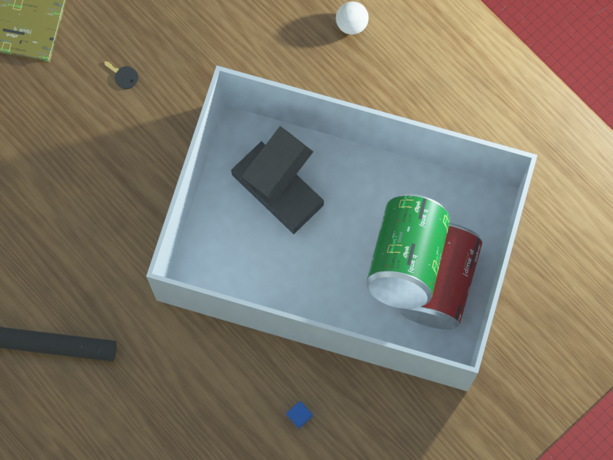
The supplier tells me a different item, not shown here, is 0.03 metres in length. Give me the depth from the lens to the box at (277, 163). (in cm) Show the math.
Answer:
True size ≈ 7.4 cm
Opposite edges: (258, 189), (296, 138)
Size in pixels = √((296 - 258)² + (189 - 138)²) = 64 px
Focal length ≈ 1580 px
Distance from the camera = focal length · true size / size in pixels = 1580 · 7.4 / 64 = 182.7 cm
